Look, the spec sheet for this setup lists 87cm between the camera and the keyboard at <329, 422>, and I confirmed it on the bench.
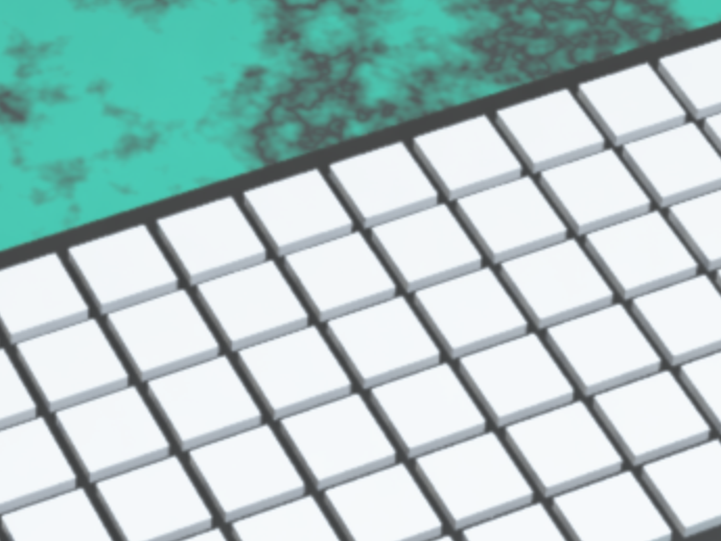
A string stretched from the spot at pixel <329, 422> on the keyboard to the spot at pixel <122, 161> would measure 12cm.
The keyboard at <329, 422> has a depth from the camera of 87cm.
